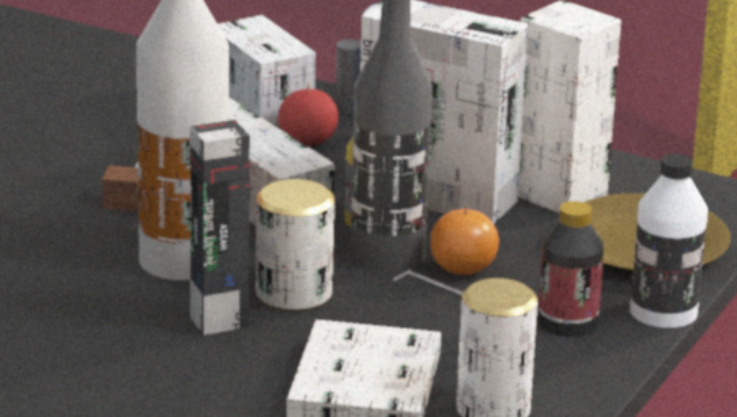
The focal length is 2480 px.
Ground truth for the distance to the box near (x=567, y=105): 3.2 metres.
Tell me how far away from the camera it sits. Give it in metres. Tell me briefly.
3.2 metres from the camera.
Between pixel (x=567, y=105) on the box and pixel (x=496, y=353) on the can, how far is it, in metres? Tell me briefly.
0.56 metres
